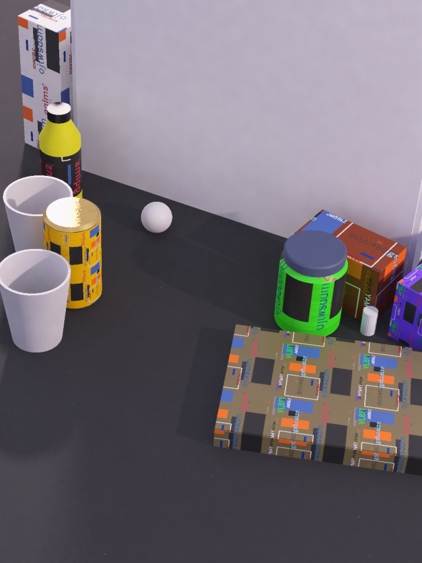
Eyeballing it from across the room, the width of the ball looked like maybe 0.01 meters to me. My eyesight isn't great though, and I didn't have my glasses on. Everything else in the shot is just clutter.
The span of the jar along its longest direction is 0.12 meters.
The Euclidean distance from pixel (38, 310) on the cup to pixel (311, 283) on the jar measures 0.3 meters.
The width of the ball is 0.04 meters.
